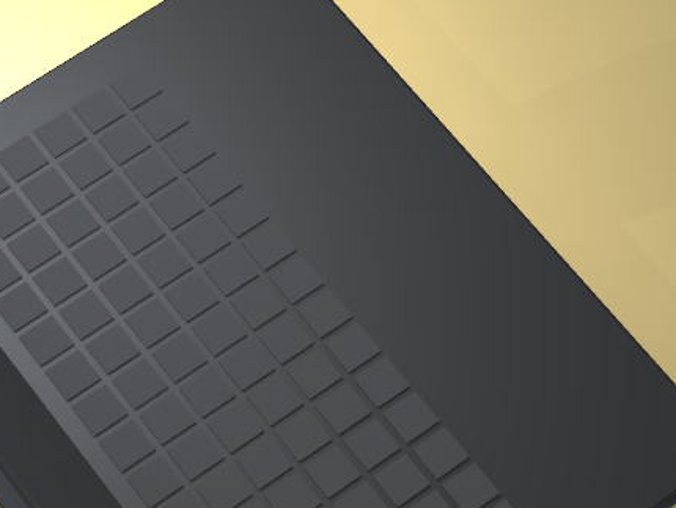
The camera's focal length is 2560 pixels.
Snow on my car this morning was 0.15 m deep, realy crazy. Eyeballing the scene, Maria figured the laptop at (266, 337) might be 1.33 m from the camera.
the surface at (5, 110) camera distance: 1.07 m.
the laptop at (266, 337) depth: 1.02 m.
